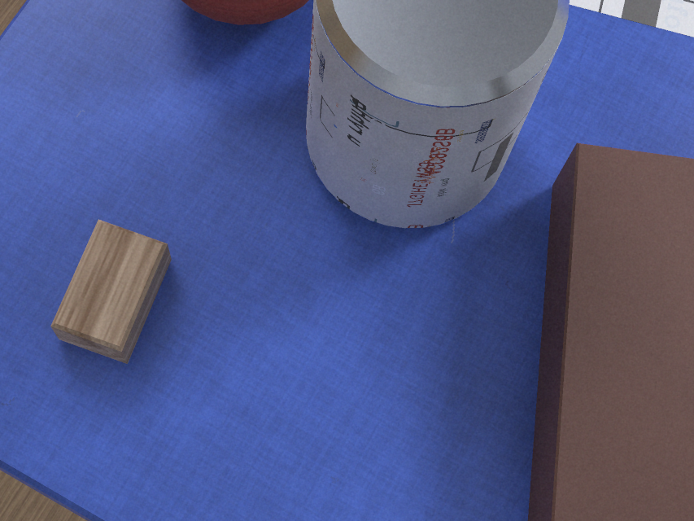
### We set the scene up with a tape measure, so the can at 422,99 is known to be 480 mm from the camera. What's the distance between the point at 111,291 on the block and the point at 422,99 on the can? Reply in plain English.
It comes to 181 mm.

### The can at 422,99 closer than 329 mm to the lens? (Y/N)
N

